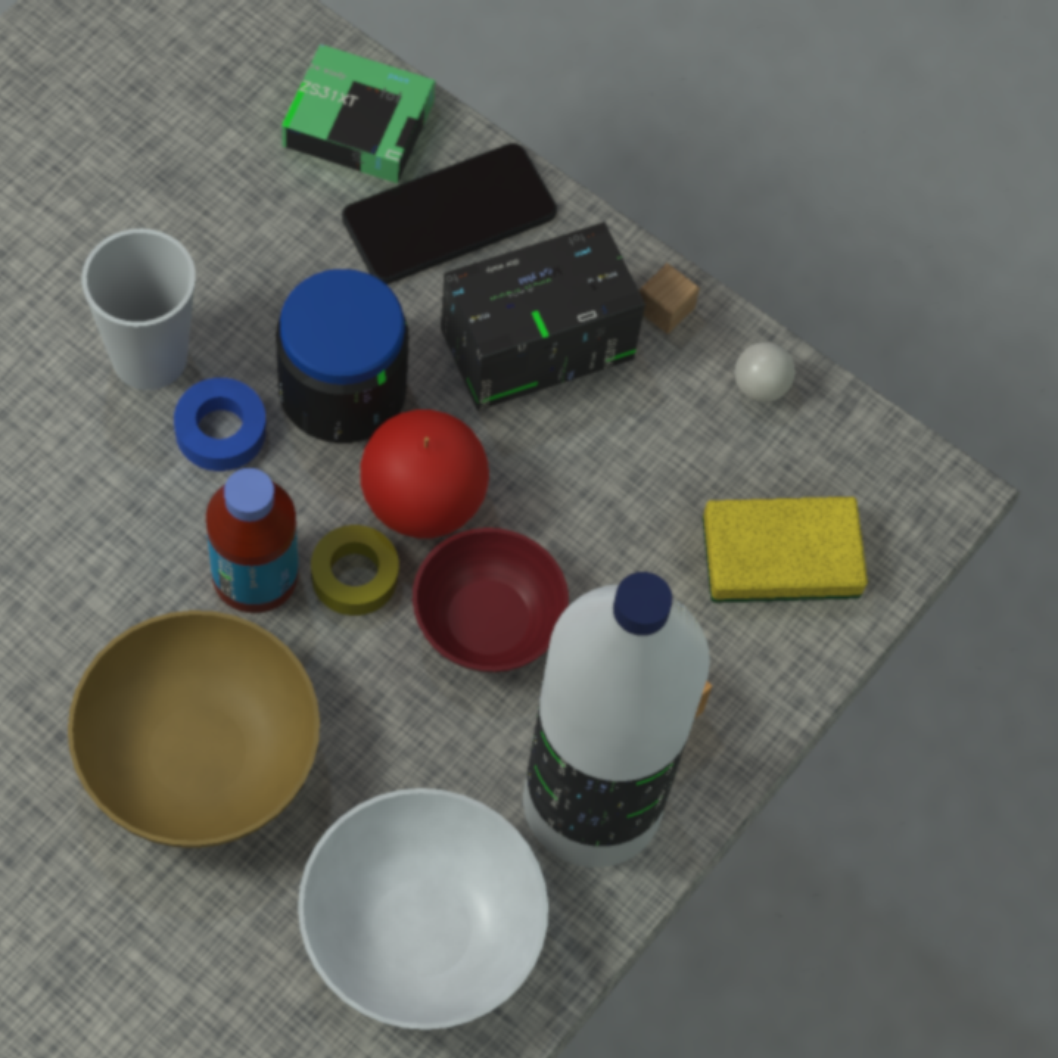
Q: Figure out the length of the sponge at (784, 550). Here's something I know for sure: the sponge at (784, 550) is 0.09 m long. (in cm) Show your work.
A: Physical size ≈ 9.0 cm (as stated)
So the length is 9.0 cm.
